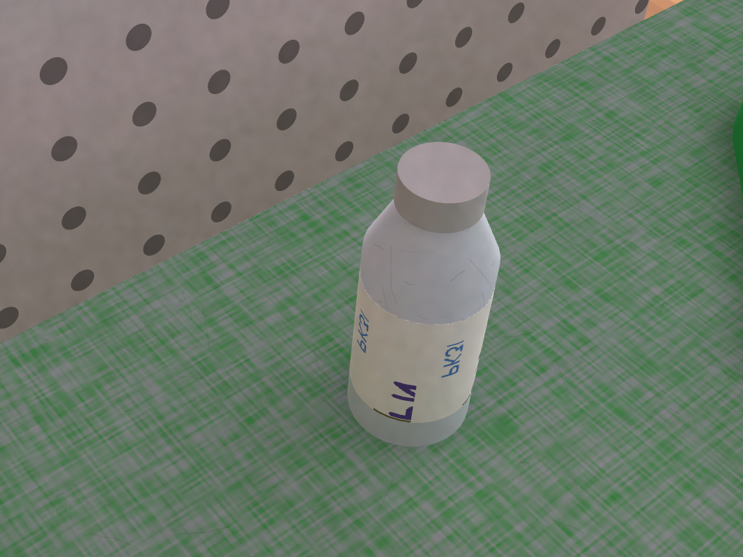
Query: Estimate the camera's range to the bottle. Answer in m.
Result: 0.393
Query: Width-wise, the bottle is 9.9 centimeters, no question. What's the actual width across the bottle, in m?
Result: 0.099
